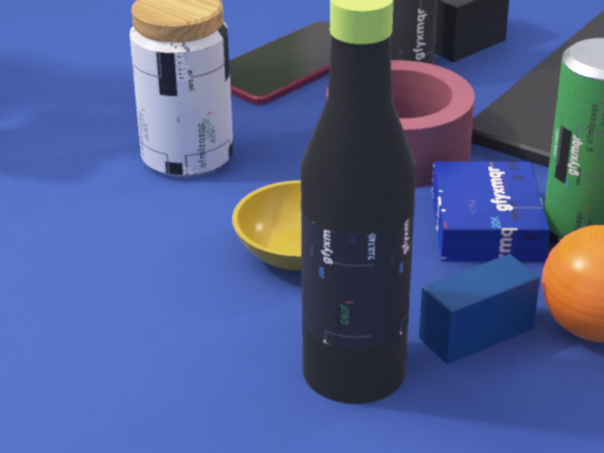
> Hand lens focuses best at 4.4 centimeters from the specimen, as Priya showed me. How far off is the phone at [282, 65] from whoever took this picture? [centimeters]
Approximately 102.4 centimeters.
